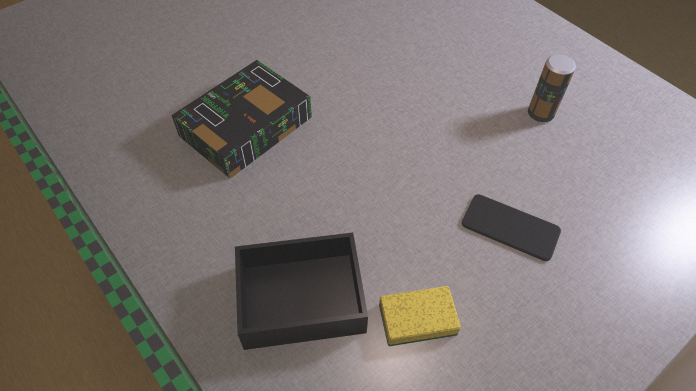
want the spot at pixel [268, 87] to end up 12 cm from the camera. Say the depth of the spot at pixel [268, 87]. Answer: around 108.1 cm
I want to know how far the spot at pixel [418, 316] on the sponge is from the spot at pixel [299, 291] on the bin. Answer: around 19.2 cm
